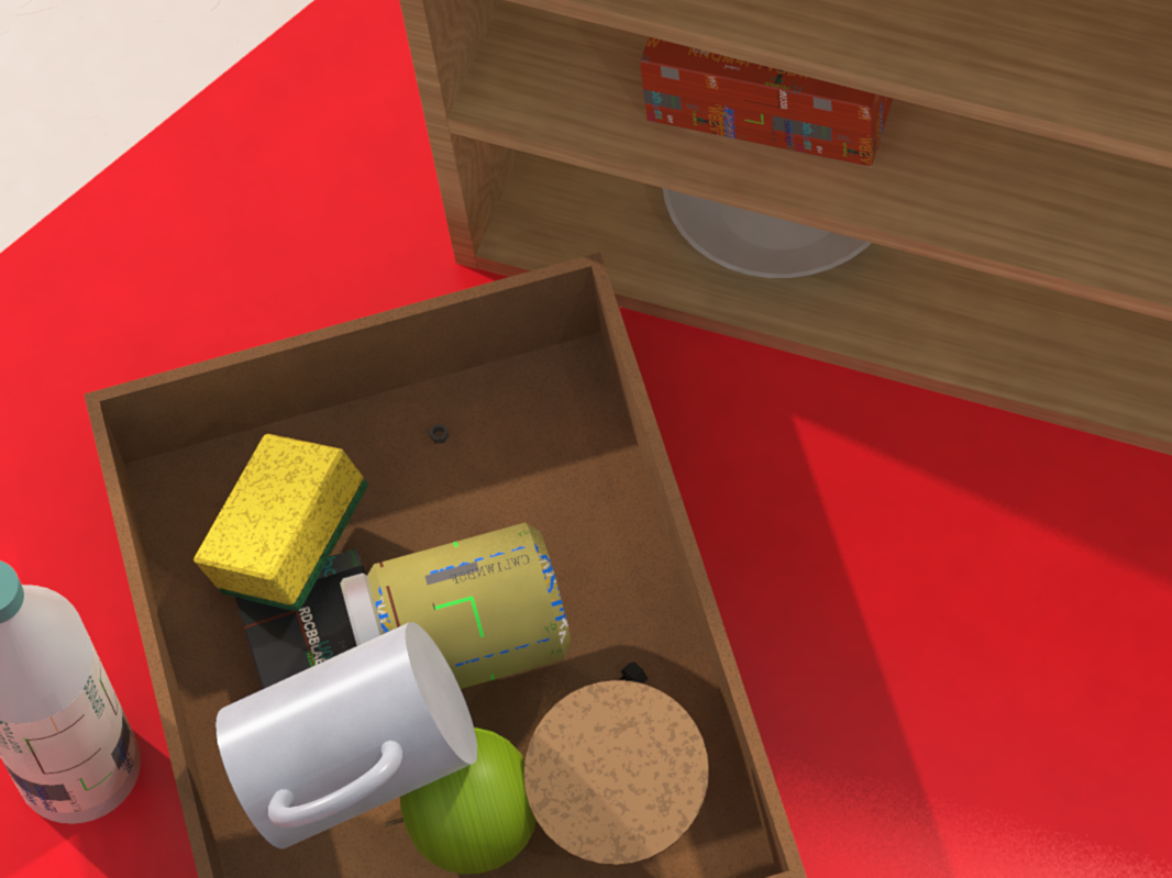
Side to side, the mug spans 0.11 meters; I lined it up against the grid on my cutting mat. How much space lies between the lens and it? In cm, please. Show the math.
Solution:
Real size: about 11.0 cm (from the question)
Edges: (313, 666), (377, 806)
Size in pixels = sqrt((377 - 313)^2 + (806 - 666)^2) = 154 px
Focal length: about 3570 px
Distance = focal length * real size / size in pixels = 3570 * 11.0 / 154 = 255.0 cm
